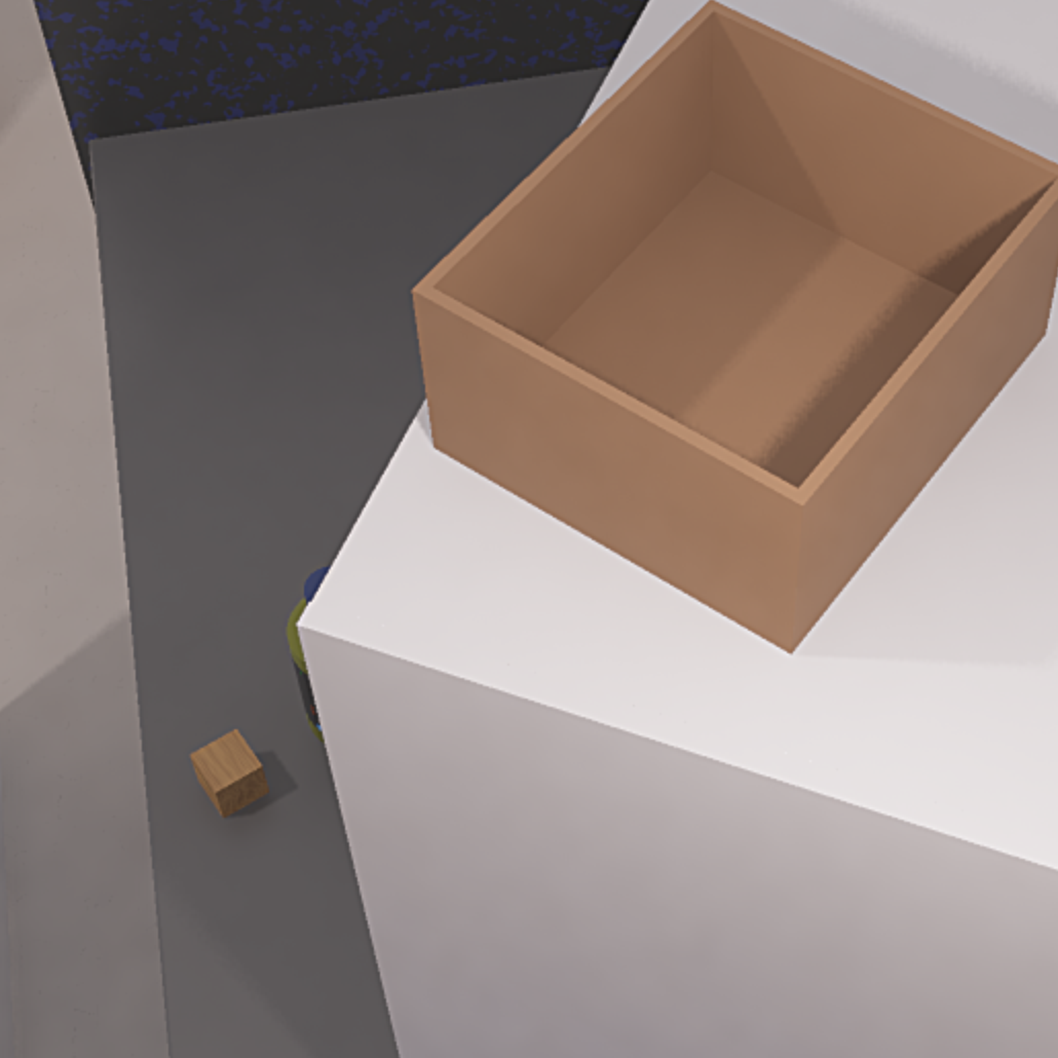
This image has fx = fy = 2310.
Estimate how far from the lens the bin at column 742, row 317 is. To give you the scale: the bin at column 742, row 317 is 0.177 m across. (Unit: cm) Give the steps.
Actual span = 17.7 cm (as stated)
Opposite edges: (527, 178), (966, 432)
Span in pixels = √((966 - 527)² + (432 - 178)²) = 507 px
Distance from the camera = focal length · actual span / span in pixels = 2310 · 17.7 / 507 = 80.6 cm
